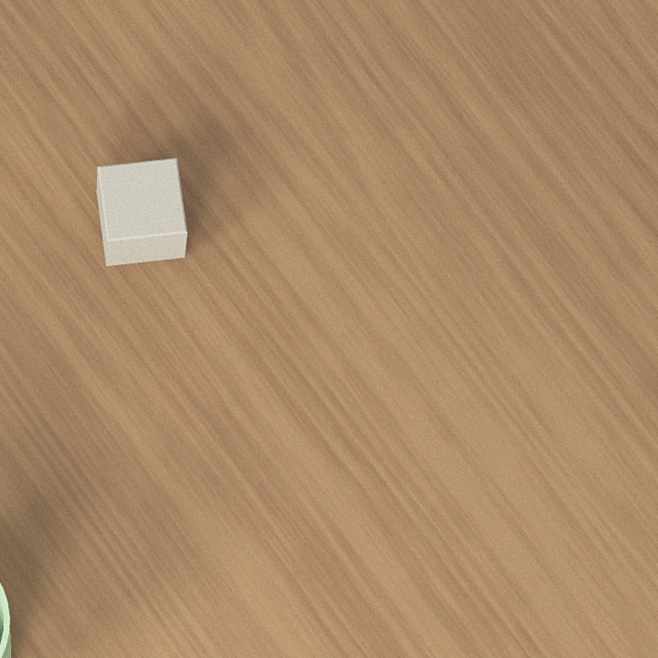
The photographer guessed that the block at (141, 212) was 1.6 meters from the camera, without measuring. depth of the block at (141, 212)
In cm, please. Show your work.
Actual size ≈ 4.6 cm
Edge pixels: (100, 216), (183, 207)
Size in pixels = √((183 − 100)² + (216 − 207)²) = 83 px
Focal length ≈ 3630 px
Depth = focal length × actual size / size in pixels = 3630 × 4.6 / 83 = 201.2 cm
